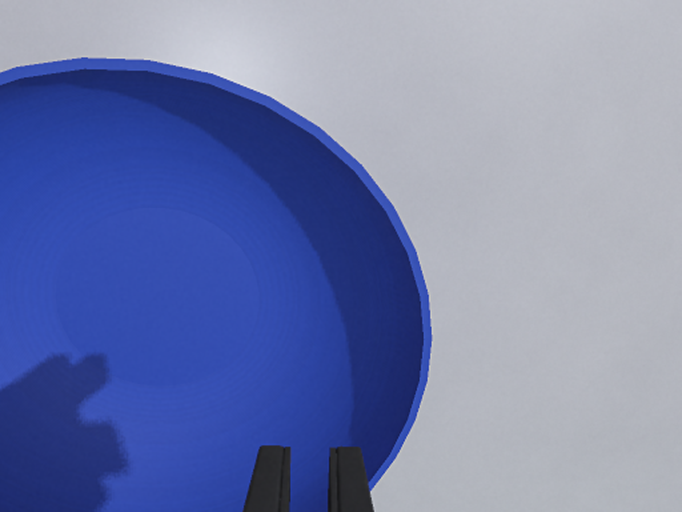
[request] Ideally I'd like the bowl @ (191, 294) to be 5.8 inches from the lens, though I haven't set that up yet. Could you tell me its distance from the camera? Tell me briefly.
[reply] That's 10.1 inches.
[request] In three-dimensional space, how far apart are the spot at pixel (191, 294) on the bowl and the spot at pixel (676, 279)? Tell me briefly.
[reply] I'd say 8.8 inches.
